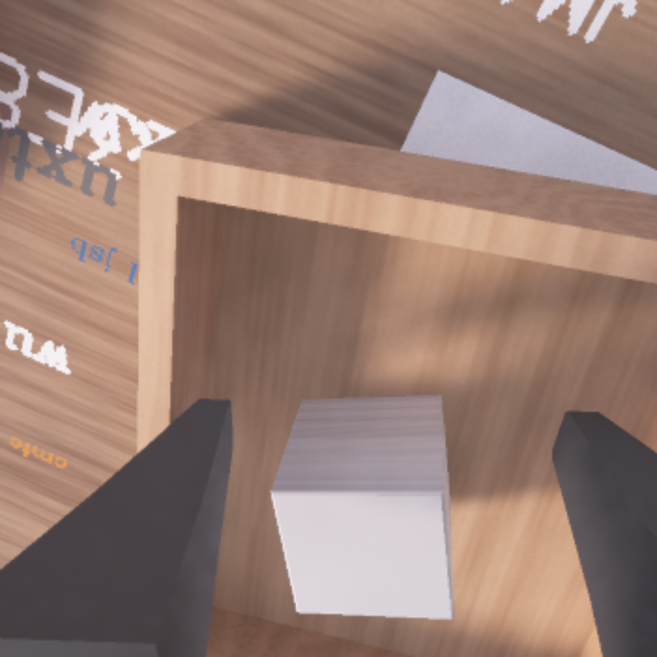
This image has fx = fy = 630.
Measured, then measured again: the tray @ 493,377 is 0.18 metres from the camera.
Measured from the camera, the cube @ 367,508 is 0.15 metres away.
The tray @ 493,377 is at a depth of 0.18 metres.
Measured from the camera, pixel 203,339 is 0.17 metres away.
